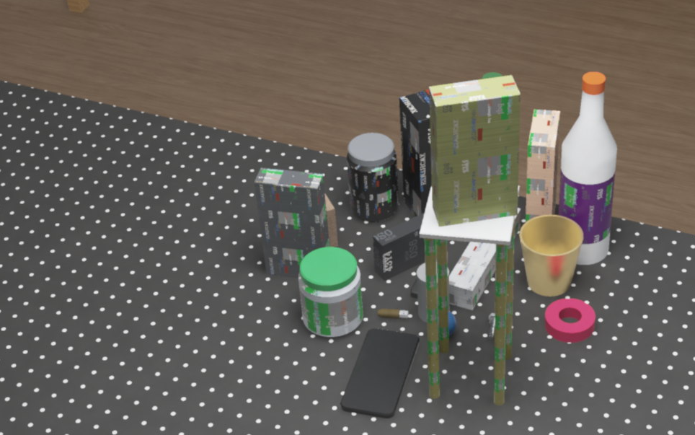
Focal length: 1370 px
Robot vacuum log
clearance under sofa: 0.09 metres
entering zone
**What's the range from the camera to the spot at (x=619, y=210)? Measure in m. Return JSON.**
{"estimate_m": 3.26}

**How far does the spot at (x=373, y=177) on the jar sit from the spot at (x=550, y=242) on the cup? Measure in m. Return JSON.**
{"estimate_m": 0.28}

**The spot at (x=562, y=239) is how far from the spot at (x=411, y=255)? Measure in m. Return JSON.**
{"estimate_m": 0.22}

